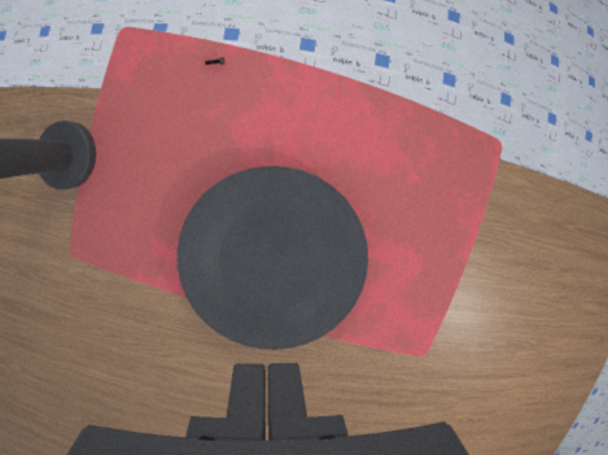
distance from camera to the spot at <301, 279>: 43.1 centimeters
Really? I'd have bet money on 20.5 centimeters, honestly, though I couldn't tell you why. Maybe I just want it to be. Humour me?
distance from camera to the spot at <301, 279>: 43.1 centimeters
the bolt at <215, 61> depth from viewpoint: 37.1 centimeters
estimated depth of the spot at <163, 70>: 37.4 centimeters
